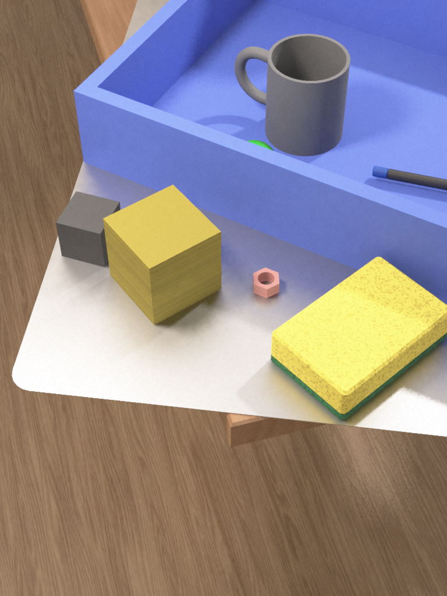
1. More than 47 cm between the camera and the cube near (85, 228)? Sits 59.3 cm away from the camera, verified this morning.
yes
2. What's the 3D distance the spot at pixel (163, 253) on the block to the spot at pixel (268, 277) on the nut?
7.7 cm
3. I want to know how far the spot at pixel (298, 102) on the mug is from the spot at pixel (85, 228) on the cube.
15.9 cm
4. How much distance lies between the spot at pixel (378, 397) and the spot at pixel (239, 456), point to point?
63.6 cm
